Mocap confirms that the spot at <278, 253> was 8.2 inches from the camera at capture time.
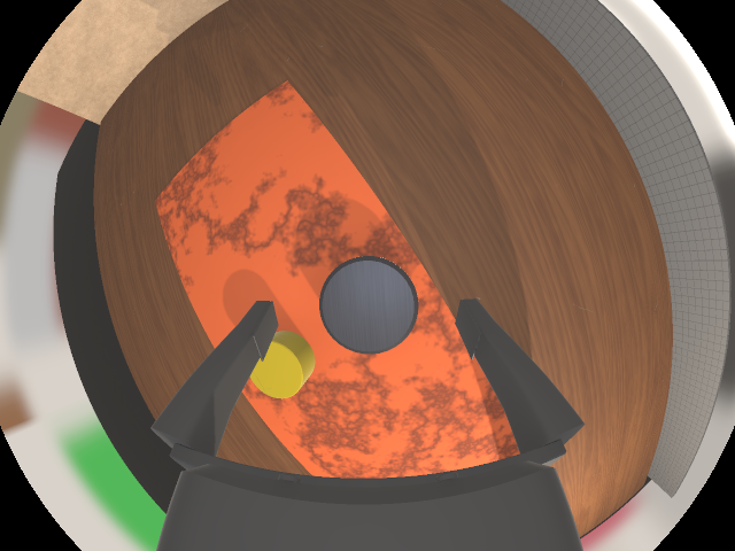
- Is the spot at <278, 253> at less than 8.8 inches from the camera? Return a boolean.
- true
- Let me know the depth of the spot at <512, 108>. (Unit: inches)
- 7.2 inches
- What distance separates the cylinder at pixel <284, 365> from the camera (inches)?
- 6.9 inches
